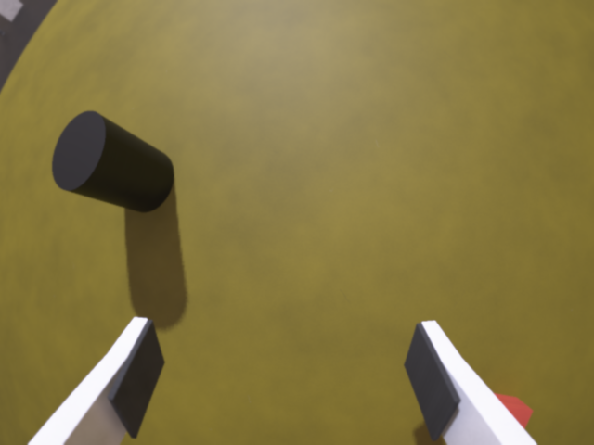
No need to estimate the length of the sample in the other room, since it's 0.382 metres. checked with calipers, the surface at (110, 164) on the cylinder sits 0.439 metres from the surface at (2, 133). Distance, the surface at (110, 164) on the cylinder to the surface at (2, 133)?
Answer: 0.439 metres
